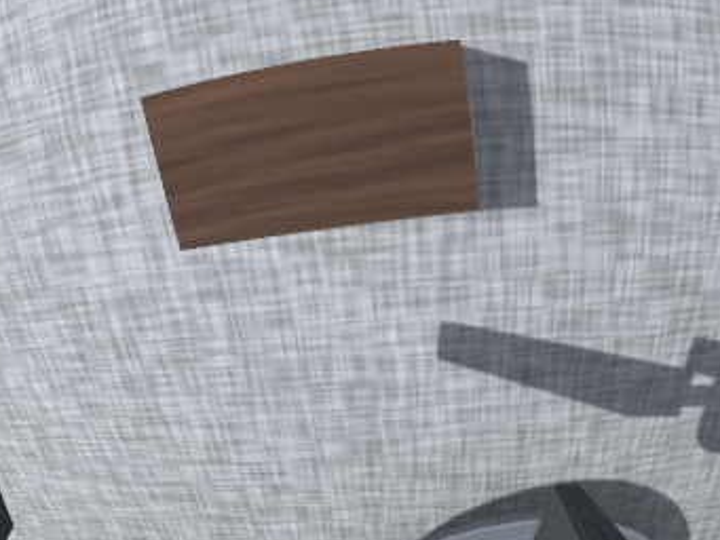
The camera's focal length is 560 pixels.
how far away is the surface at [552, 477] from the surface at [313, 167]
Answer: It comes to 18.1 cm.
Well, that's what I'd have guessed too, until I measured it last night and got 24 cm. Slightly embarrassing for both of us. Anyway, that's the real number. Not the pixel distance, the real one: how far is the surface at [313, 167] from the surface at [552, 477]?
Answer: No need to estimate: it's 24 cm.
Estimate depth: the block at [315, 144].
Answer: 20.1 cm from the camera.
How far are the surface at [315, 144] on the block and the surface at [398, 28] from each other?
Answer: Straight line: 7 cm.
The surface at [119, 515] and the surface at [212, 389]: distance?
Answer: I get 14.8 cm.
